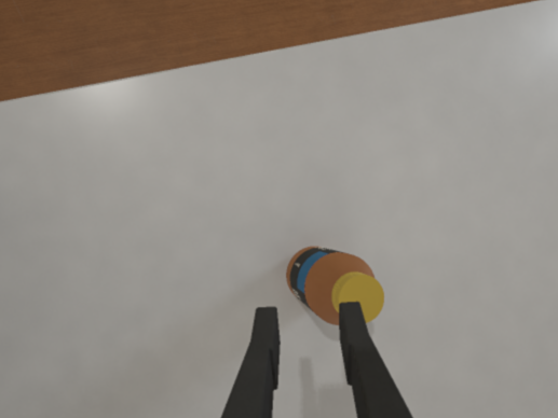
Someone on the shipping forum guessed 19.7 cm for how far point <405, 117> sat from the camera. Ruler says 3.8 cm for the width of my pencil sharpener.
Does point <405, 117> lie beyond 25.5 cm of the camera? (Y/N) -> Y.
